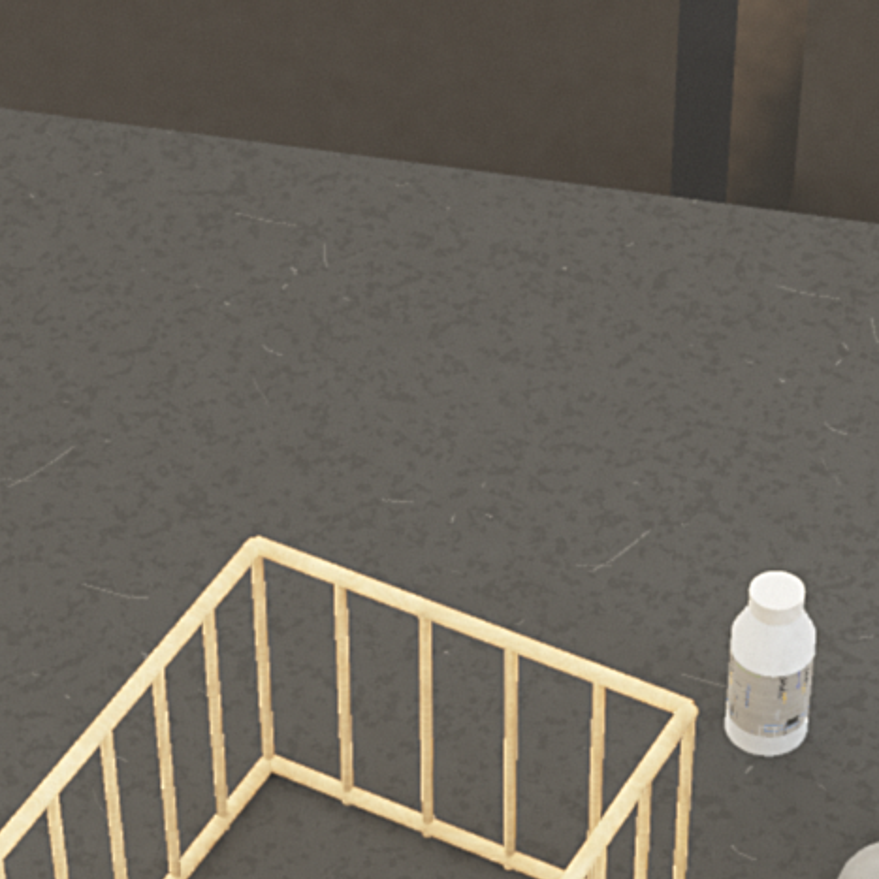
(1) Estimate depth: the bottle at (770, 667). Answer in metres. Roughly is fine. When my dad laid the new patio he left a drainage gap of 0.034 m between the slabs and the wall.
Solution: 2 m
